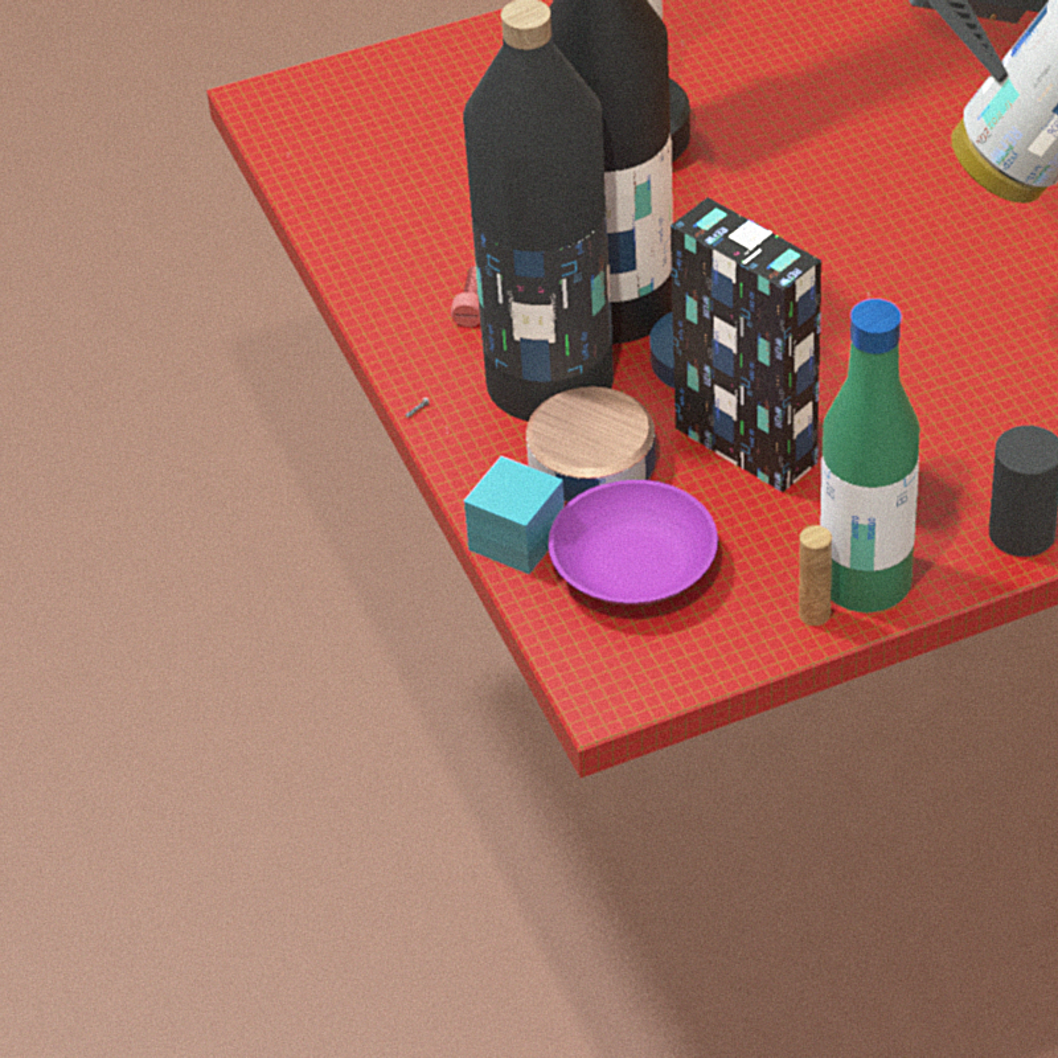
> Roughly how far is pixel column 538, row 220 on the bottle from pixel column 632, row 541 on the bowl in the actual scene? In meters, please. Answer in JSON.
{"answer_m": 0.22}
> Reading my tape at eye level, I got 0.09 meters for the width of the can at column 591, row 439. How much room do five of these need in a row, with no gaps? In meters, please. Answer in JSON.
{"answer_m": 0.45}
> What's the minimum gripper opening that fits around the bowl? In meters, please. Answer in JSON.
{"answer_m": 0.11}
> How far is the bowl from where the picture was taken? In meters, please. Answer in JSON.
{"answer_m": 2.12}
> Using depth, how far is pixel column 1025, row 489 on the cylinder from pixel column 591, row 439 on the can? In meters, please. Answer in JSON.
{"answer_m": 0.3}
